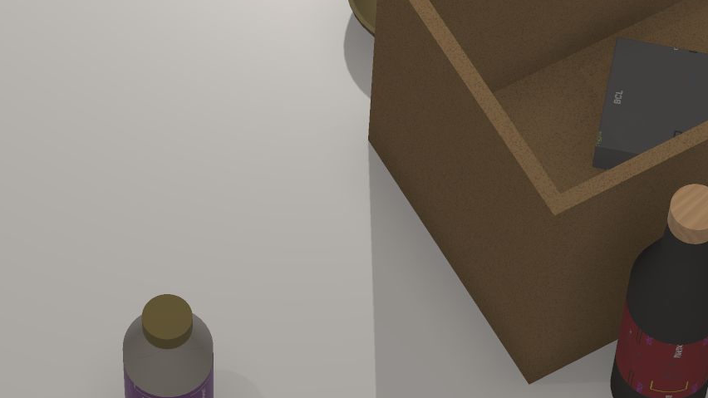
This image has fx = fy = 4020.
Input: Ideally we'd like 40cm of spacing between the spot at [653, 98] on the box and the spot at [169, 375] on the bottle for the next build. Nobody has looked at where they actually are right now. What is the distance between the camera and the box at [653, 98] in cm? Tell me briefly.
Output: About 256cm.
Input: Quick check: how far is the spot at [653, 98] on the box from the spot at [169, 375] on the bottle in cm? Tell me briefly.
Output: ~39cm
